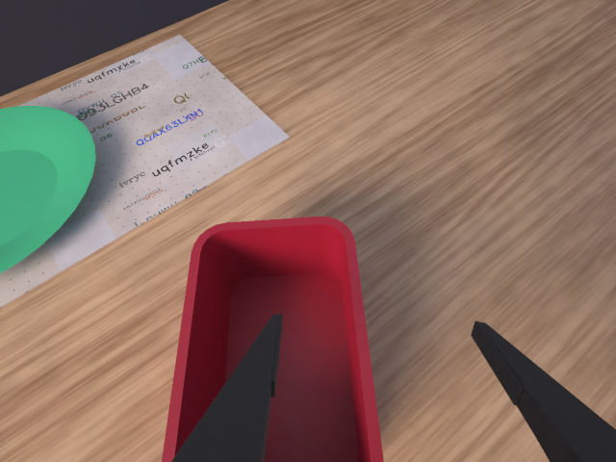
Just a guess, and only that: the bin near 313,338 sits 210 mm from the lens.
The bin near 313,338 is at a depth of 244 mm.
